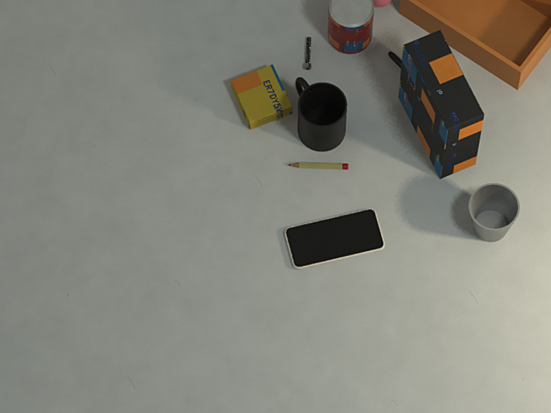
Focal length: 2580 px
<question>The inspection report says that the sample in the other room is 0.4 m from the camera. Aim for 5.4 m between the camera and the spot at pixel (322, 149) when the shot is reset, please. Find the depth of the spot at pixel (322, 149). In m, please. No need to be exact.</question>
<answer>around 4.2 m</answer>
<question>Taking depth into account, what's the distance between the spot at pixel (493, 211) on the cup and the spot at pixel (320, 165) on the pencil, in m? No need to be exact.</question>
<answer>around 0.3 m</answer>
